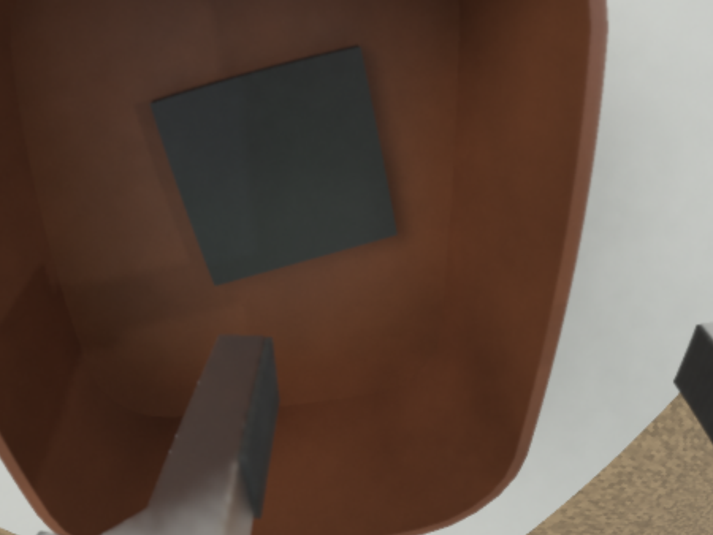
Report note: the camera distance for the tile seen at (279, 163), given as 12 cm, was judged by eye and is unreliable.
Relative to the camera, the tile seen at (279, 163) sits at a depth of 13.9 cm.
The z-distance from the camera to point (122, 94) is 12.5 cm.
